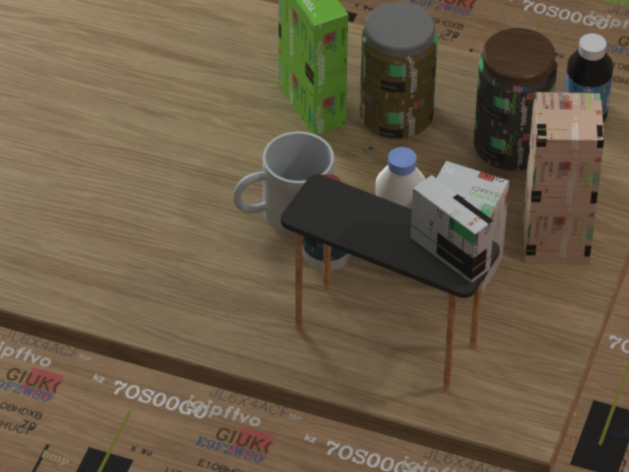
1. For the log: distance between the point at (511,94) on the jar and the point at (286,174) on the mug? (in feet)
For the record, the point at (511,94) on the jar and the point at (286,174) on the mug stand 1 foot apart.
1
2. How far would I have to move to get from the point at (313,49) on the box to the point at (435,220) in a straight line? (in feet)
1.4
